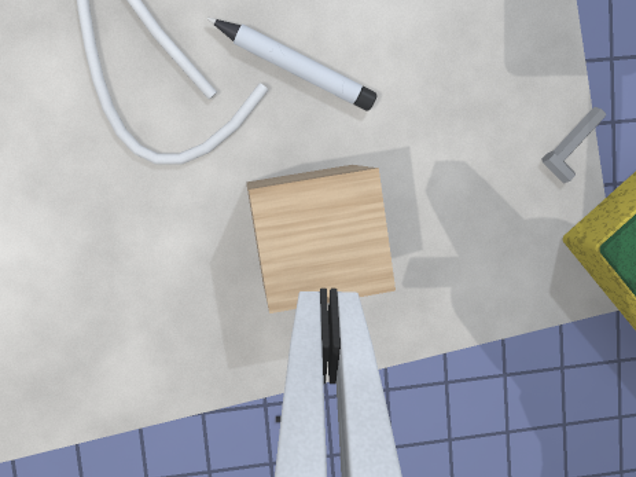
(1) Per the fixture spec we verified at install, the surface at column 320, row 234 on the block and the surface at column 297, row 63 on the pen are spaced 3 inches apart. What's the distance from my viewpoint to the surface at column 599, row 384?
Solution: approximately 11.2 inches
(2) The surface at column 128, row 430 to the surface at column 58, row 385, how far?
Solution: approximately 1.5 inches
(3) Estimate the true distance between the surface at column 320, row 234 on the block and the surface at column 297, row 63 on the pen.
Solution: 3 inches
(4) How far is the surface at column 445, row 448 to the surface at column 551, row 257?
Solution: approximately 4.1 inches
